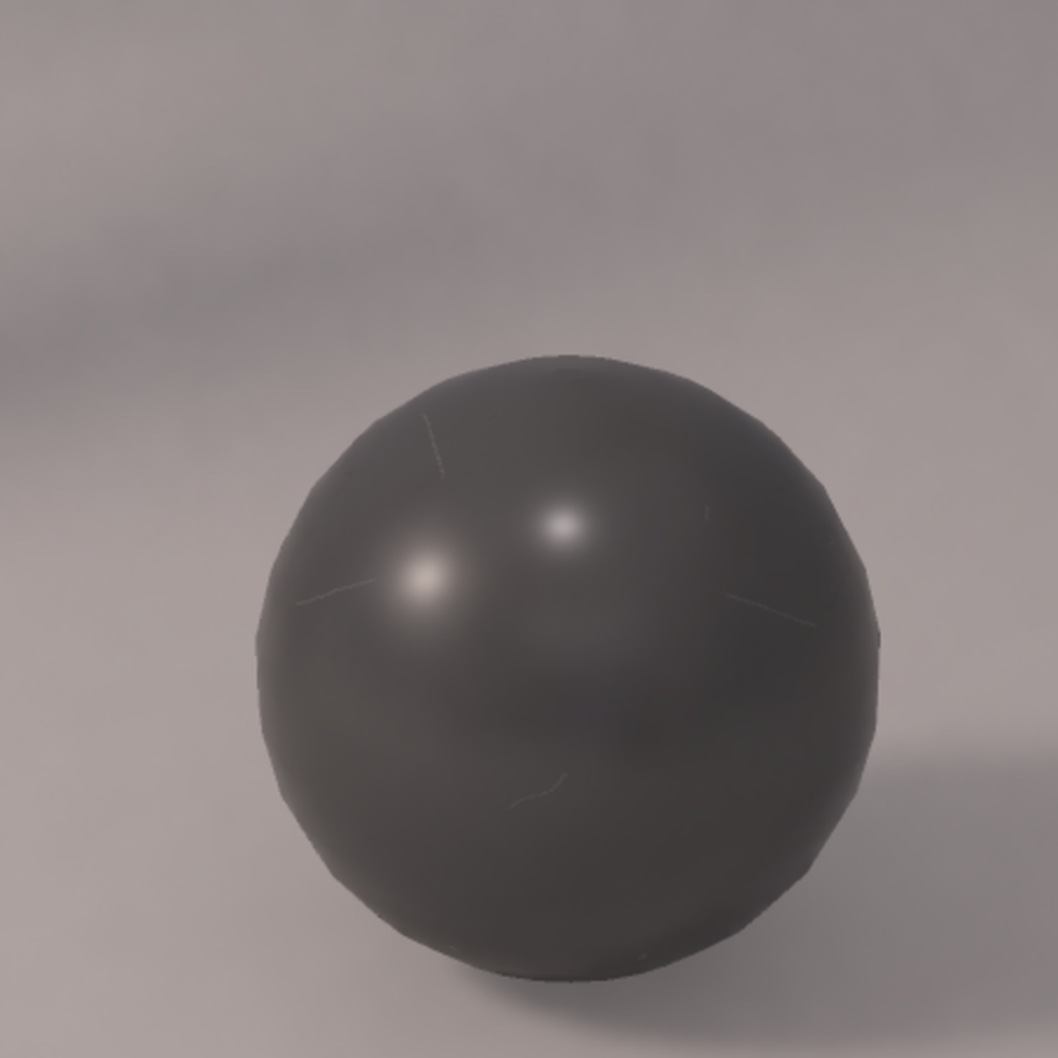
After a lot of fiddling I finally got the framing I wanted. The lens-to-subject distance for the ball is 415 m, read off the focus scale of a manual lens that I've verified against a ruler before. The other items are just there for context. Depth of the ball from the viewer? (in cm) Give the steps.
415 m can't be right, so I'll go by the picture.
True size ≈ 6.4 cm
Edges: (290, 807), (843, 530)
Apparent size = √((843 − 290)² + (807 − 530)²) = 618 px
Focal length ≈ 3990 px
Depth = focal length × true size / apparent size = 3990 × 6.4 / 618 = 41.3 cm
